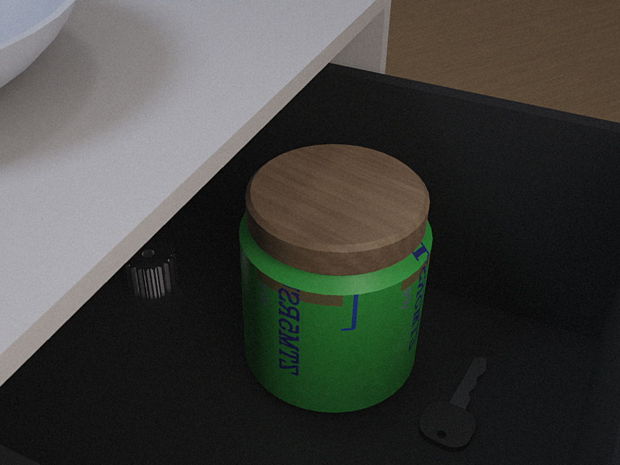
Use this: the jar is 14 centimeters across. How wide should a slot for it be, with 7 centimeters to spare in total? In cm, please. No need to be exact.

That would be 21 centimeters.

